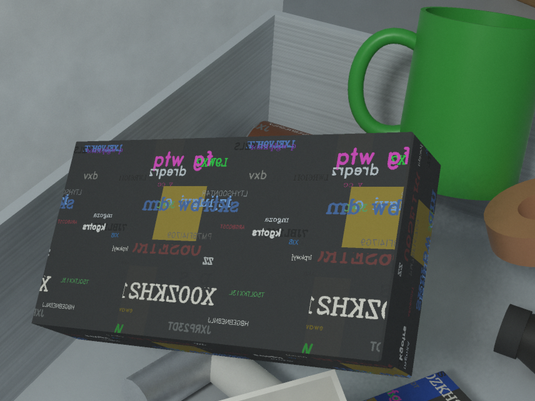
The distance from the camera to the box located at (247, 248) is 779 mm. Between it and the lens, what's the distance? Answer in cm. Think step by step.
Distance from the camera ≈ 77.9 cm (given)
No estimate is needed, so the answer is 77.9 cm.
